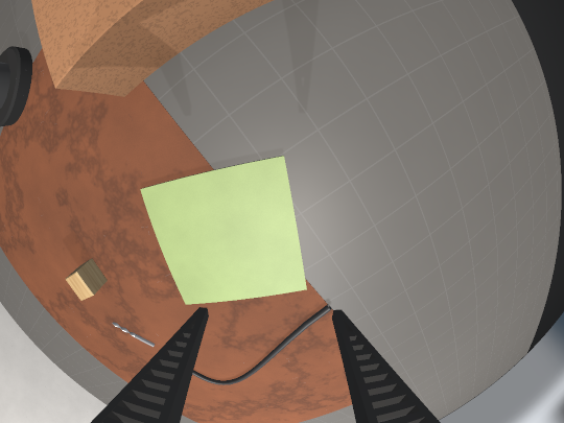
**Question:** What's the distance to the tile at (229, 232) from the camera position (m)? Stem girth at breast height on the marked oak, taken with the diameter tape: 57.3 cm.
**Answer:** Around 0.171 m

